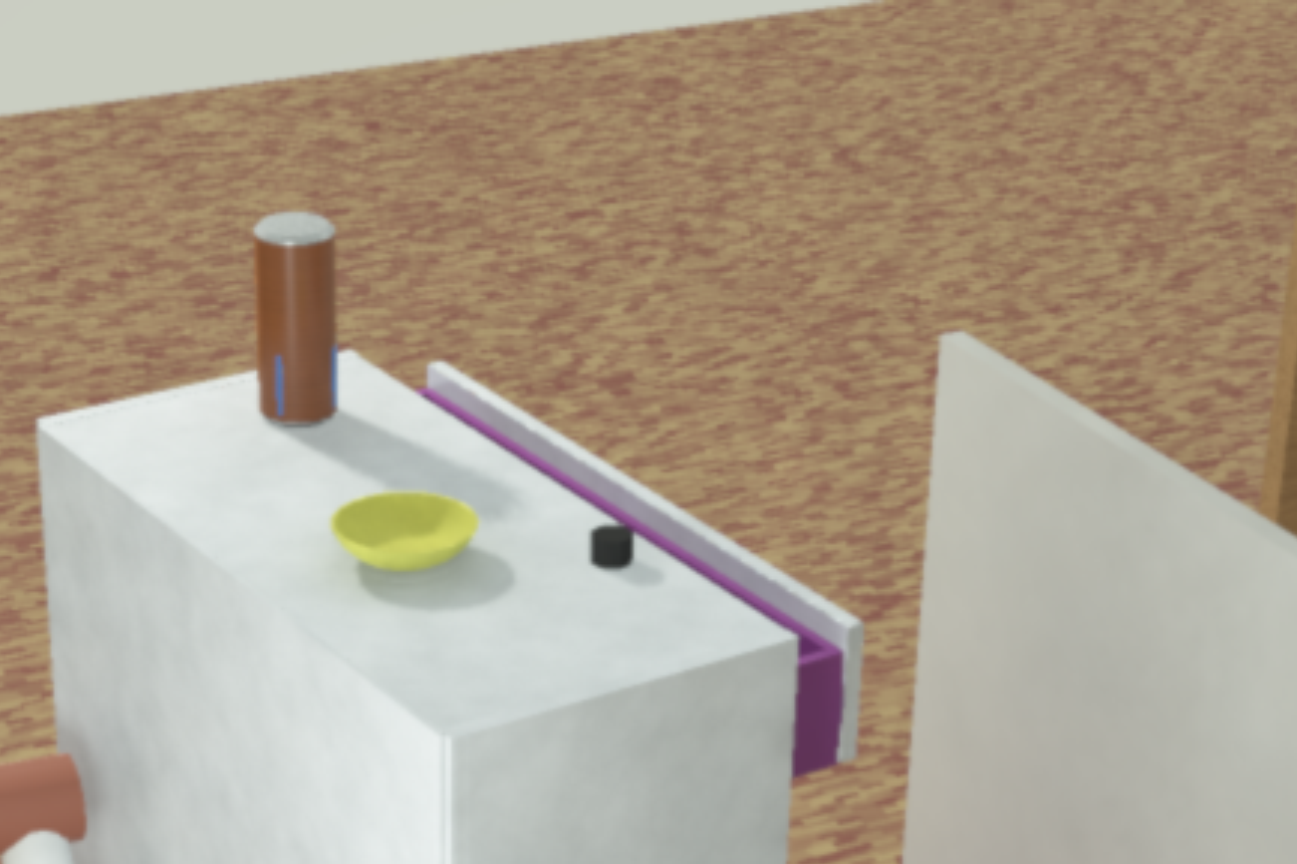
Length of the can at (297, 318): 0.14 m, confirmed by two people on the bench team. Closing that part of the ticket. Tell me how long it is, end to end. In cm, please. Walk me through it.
Real span = 14.0 cm (given)
So the length is 14.0 cm.
